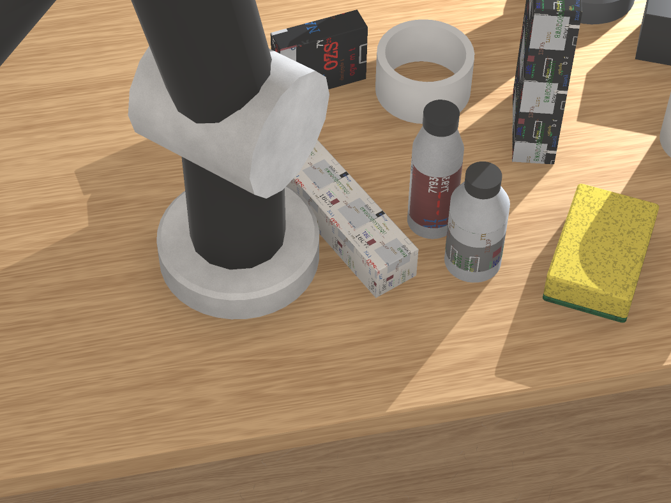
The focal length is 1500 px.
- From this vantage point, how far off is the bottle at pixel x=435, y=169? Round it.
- It's 1.26 meters away.
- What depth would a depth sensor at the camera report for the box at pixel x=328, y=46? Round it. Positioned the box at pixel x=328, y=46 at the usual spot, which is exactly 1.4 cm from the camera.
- Roughly 1.4 meters. The 1.4 cm figure must have the wrong number or unit.
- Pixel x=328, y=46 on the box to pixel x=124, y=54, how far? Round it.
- Around 0.21 meters, point to point.
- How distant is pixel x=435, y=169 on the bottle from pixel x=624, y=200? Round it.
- Approximately 0.18 meters.
